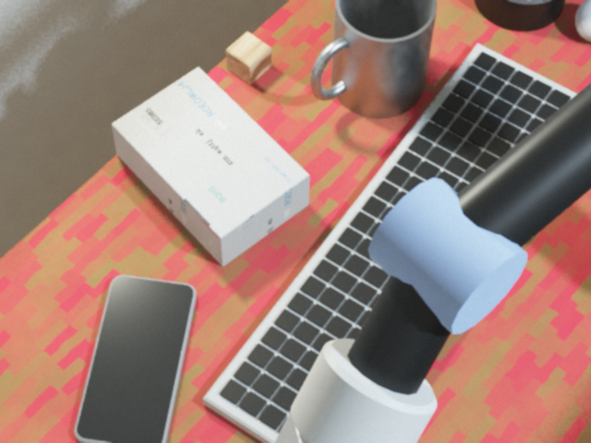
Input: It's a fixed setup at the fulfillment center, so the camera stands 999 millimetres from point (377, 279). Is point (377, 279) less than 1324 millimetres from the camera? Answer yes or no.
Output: Yes.
